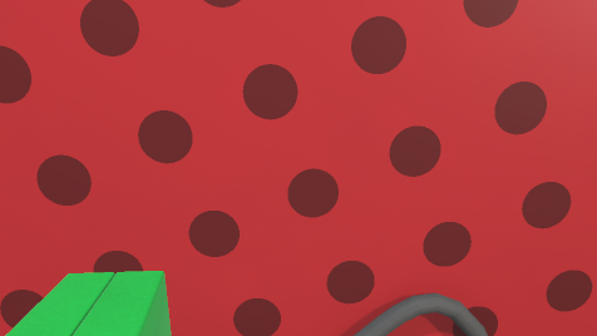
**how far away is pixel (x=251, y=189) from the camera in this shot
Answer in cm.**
15 cm

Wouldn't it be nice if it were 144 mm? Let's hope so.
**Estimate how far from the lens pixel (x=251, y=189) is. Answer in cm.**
15 cm

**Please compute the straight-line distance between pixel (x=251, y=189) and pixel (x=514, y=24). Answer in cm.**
10 cm

